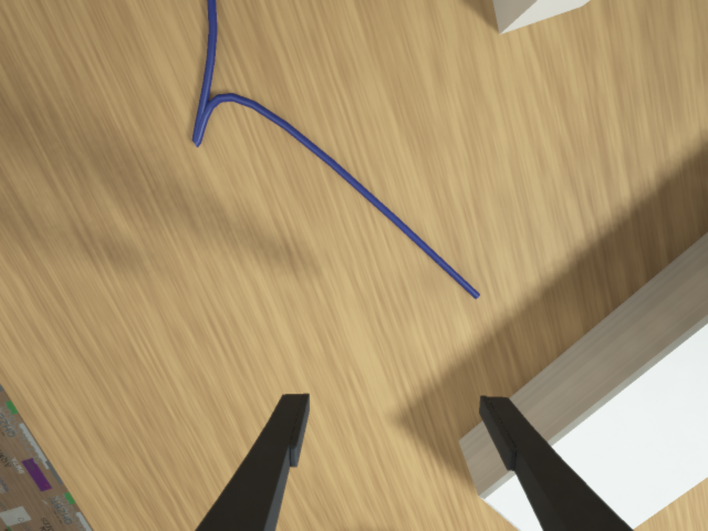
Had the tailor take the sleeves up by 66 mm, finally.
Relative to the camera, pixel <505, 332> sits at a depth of 170 mm.
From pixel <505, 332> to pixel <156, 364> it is 153 mm.
